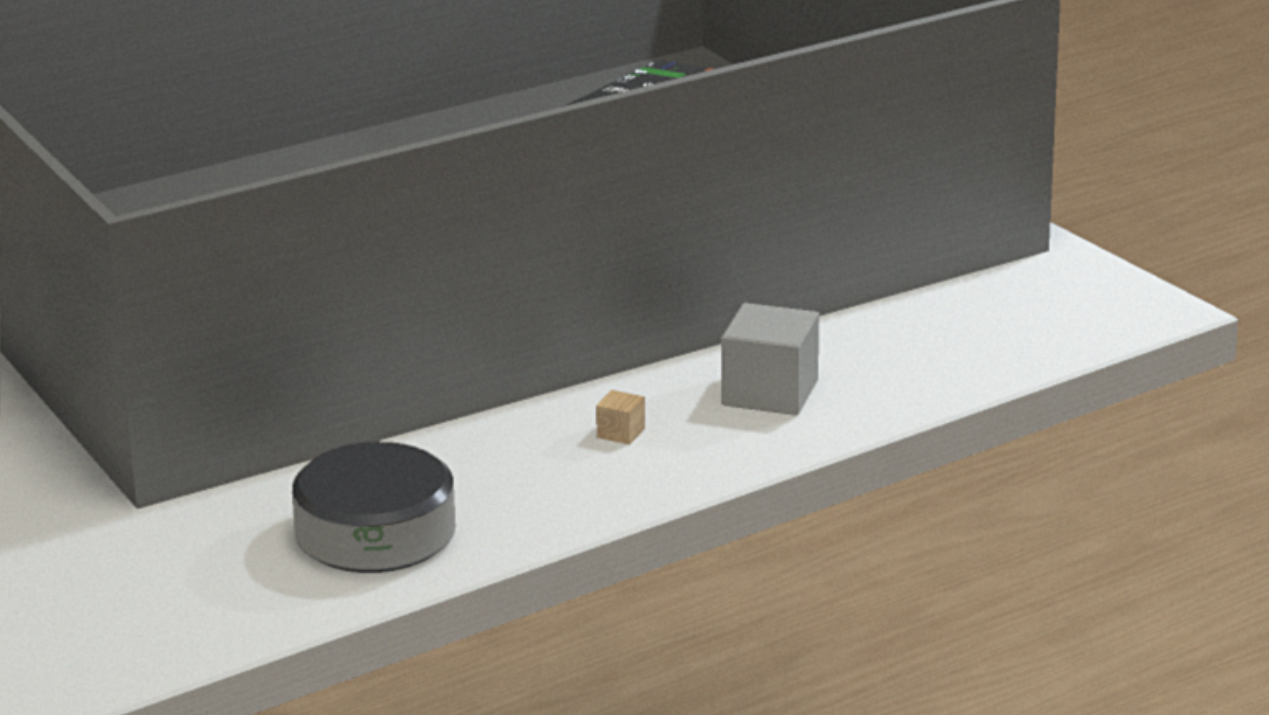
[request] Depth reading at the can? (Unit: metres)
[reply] 1.63 m
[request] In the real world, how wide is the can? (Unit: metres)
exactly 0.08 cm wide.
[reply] Roughly 0.08 m. The 0.08 cm figure must have the wrong number or unit.
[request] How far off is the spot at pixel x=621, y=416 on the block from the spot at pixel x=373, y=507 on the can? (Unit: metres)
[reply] 0.18 m
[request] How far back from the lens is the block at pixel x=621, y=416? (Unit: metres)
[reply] 1.74 m
